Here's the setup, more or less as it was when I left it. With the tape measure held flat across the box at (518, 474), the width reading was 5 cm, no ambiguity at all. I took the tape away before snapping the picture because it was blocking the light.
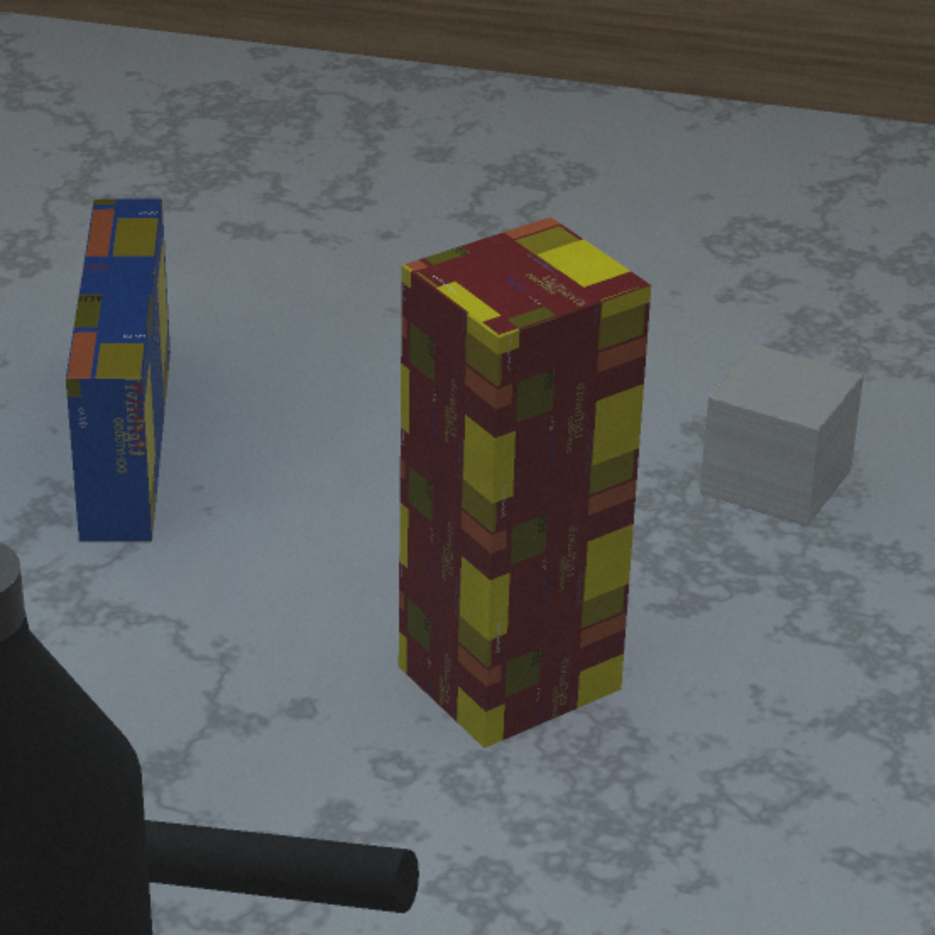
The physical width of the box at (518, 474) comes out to 5 cm.
